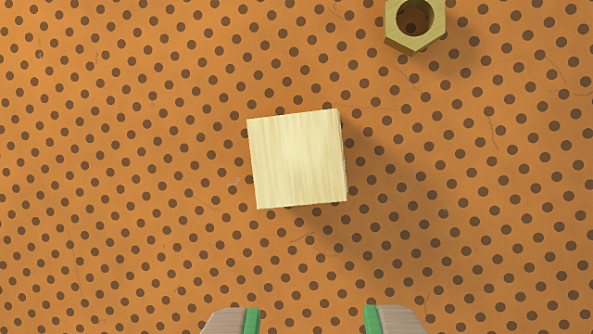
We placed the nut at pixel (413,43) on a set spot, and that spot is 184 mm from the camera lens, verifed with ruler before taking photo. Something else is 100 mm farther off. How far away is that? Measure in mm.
284
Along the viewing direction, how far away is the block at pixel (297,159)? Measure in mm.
170
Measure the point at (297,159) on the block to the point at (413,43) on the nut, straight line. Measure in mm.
75
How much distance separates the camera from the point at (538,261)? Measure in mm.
197
